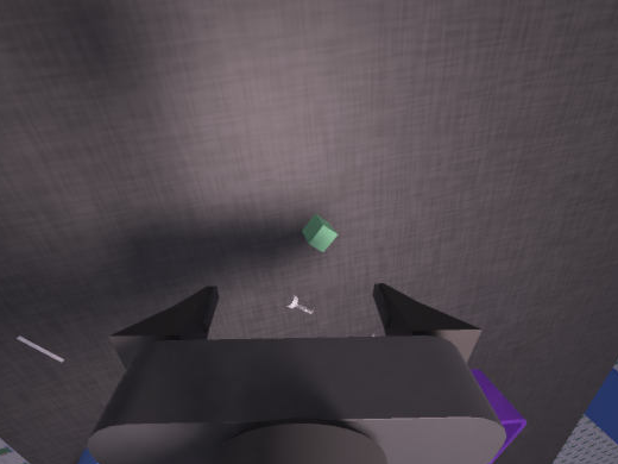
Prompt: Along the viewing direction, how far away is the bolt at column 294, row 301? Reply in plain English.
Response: The camera sees the bolt at column 294, row 301 at a depth of 30.4 centimeters.

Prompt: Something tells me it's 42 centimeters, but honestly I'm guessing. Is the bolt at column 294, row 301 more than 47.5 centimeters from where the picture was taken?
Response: no

